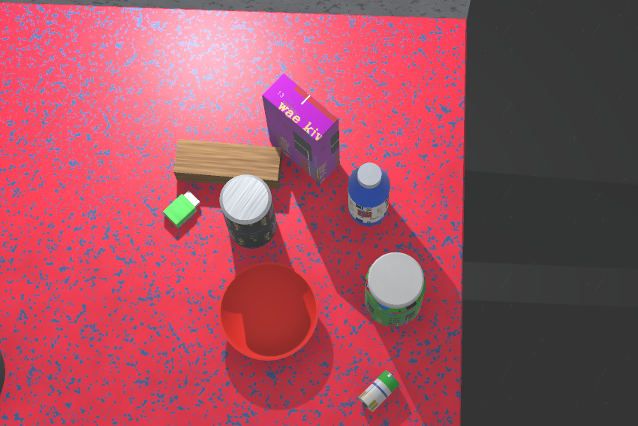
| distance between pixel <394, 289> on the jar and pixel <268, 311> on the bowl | 0.2 m |
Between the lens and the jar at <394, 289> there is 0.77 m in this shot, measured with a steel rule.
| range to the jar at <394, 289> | 0.77 m |
